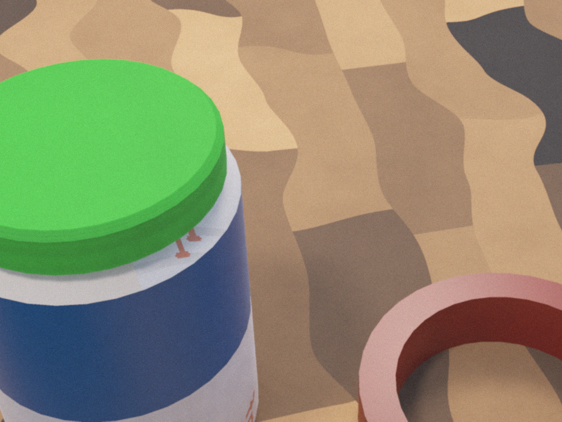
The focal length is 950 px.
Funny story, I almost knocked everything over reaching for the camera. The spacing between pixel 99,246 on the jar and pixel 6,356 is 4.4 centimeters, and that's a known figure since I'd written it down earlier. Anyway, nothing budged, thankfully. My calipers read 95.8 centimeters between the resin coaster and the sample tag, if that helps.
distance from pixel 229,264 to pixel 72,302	3.9 centimeters
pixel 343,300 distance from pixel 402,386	3.9 centimeters
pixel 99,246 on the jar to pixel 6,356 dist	4.4 centimeters
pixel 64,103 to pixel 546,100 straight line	23.2 centimeters
